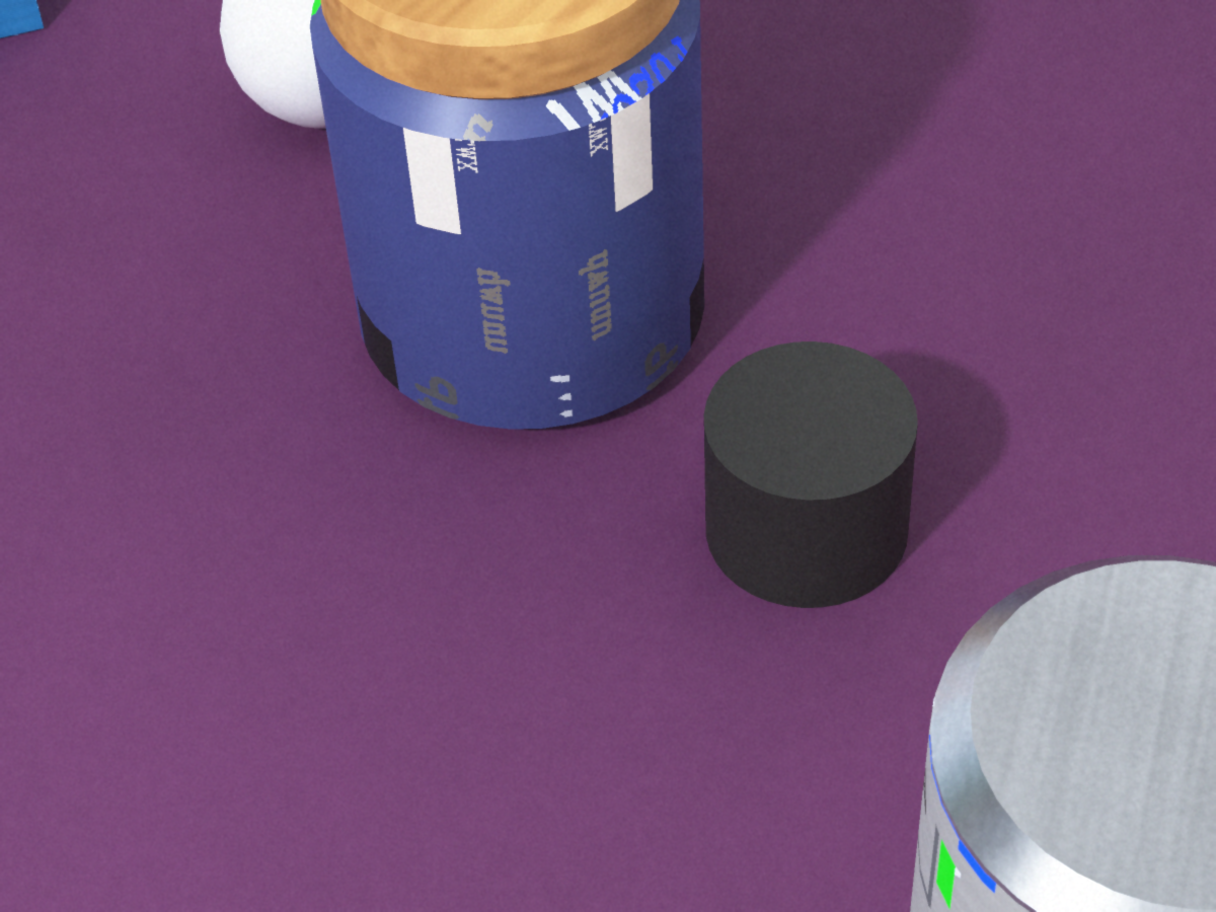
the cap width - 1.4 in
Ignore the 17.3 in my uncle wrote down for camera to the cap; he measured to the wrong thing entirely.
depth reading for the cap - 16.4 in
